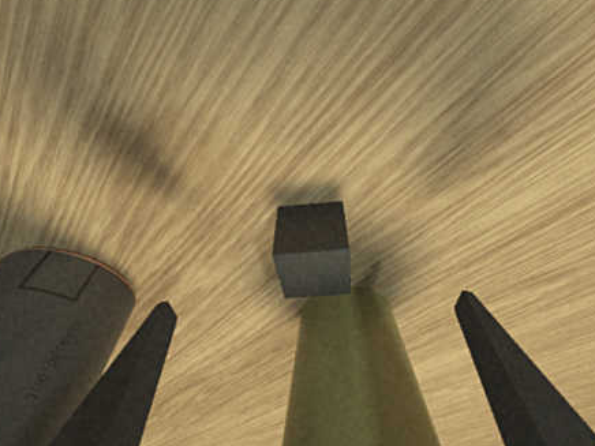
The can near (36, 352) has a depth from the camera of 12.8 centimeters.
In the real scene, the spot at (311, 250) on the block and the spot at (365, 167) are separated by 4.1 centimeters, point to point.
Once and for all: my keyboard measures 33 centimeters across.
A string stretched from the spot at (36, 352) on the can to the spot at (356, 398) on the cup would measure 13 centimeters.
